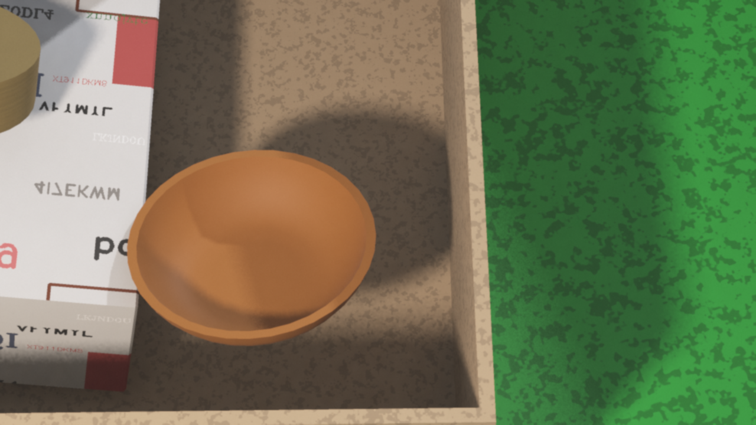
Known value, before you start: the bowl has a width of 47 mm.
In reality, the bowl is 47 mm wide.
